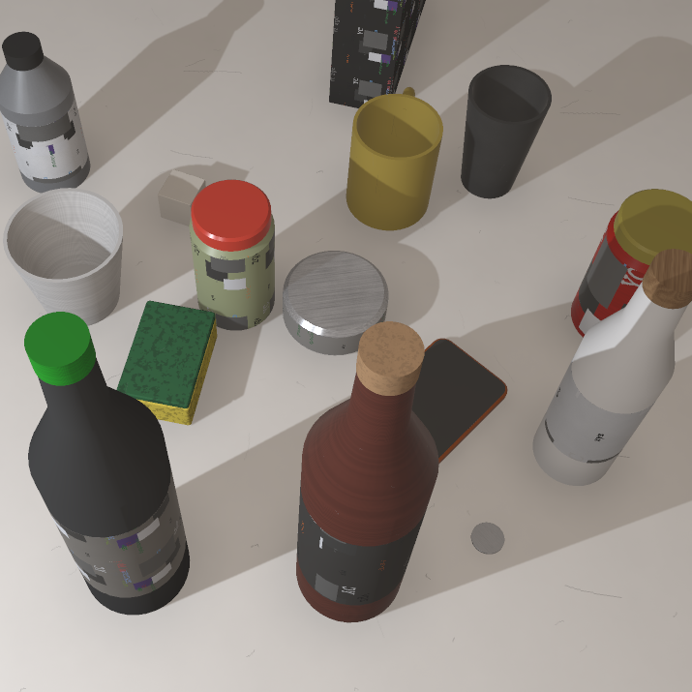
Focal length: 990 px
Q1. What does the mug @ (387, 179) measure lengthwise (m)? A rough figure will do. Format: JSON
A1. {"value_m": 0.11}

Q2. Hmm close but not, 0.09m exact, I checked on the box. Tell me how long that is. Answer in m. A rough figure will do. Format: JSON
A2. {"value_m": 0.09}

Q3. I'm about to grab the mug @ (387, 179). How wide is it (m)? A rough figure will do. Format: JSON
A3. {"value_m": 0.06}

